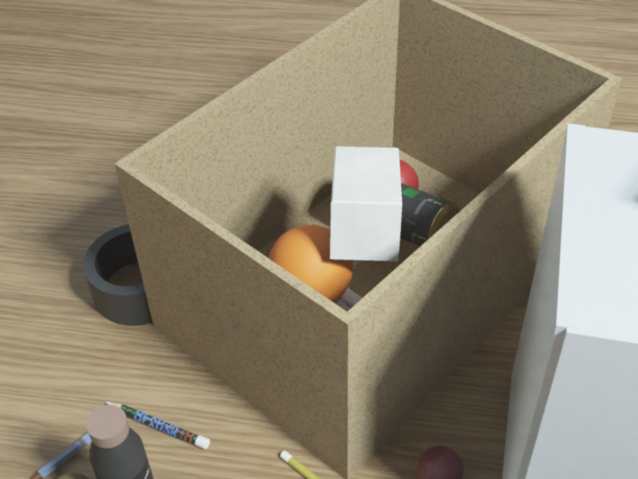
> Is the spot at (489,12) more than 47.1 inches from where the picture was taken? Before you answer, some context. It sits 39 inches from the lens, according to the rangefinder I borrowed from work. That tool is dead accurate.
nope
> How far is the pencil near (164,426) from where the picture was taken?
approx. 24.9 inches
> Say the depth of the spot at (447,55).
approx. 28.6 inches
